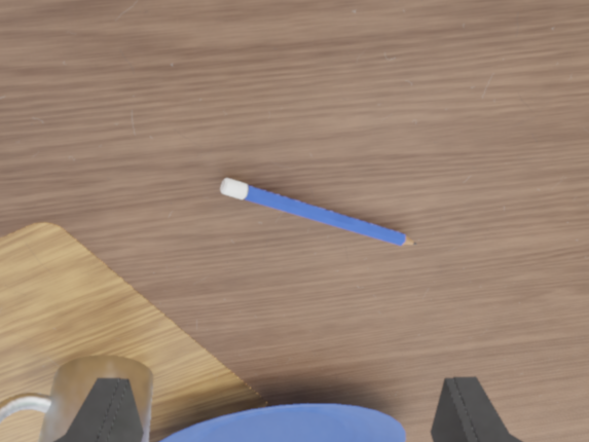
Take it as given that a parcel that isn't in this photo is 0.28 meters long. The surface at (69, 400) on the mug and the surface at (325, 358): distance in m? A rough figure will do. 0.18 meters
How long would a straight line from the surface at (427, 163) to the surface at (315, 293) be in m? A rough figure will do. 0.11 meters
